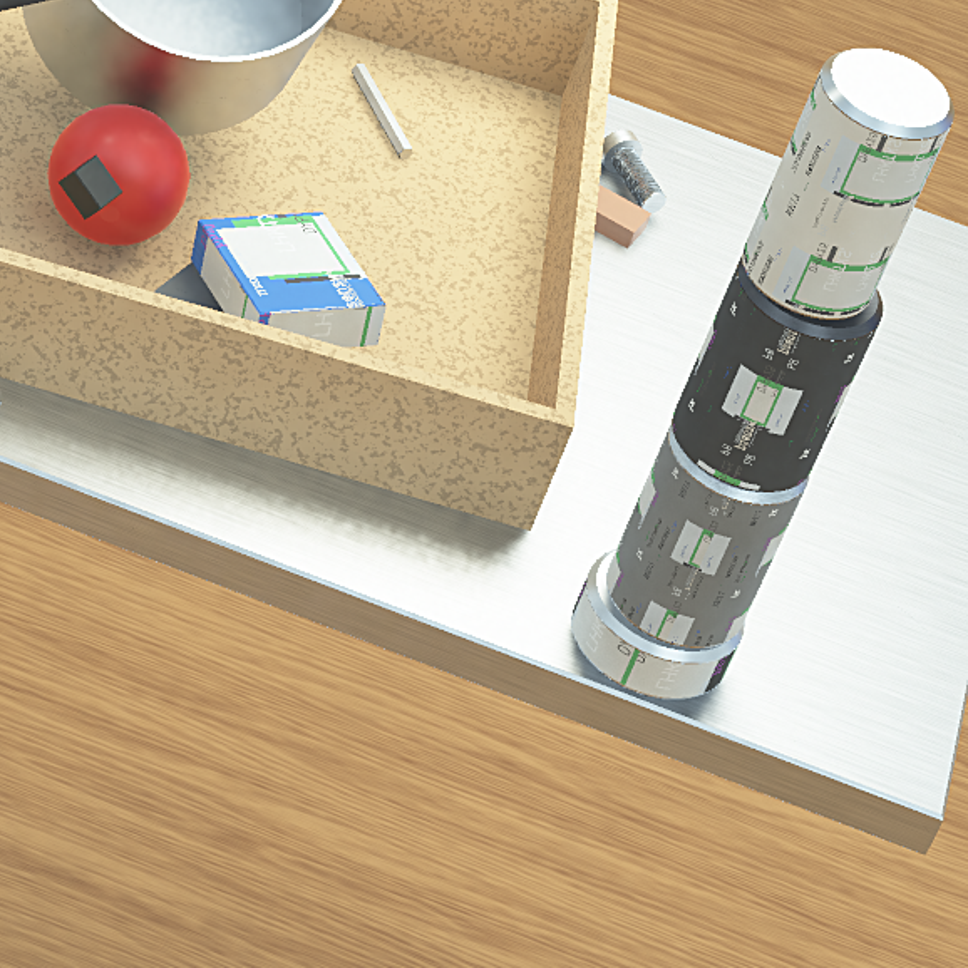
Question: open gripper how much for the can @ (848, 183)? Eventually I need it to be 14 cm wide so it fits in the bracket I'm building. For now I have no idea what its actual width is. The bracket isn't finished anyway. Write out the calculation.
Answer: Depth ≈ 234.4 cm
Edge pixels: (785, 156), (910, 213)
Apparent size = √((910 − 785)² + (213 − 156)²) = 137 px
Focal length ≈ 4950 px
True size = depth × apparent size ÷ focal length = 234.4 × 137 ÷ 4950 = 6.5 cm
